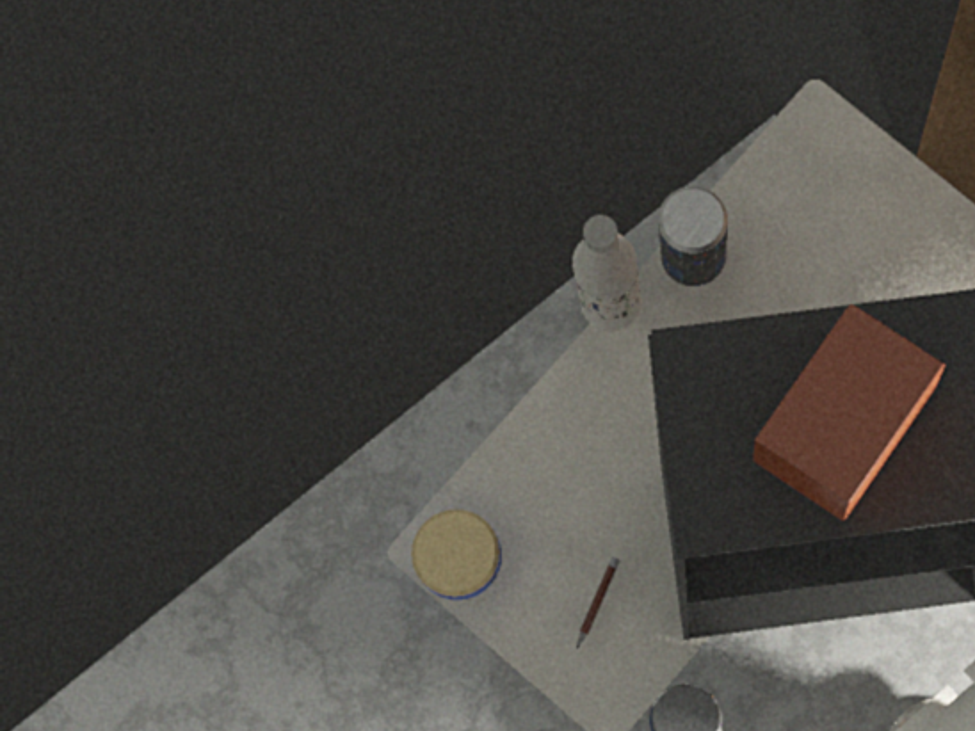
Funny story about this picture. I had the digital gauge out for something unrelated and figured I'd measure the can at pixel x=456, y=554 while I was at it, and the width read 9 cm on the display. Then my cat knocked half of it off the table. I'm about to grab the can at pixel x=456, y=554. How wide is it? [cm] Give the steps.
Physical size = 9.0 cm (as stated)
There's nothing to calculate: the width is 9.0 cm.
